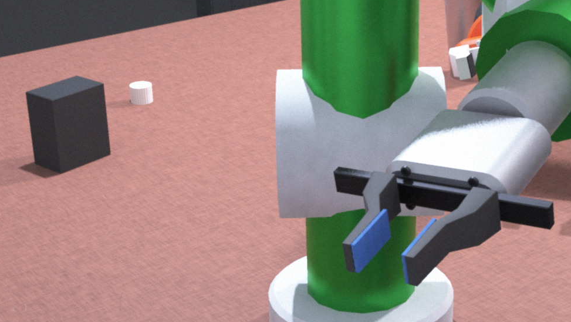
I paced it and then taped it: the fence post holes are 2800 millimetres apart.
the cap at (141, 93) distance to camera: 1275 millimetres.
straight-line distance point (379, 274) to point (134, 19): 3416 millimetres.
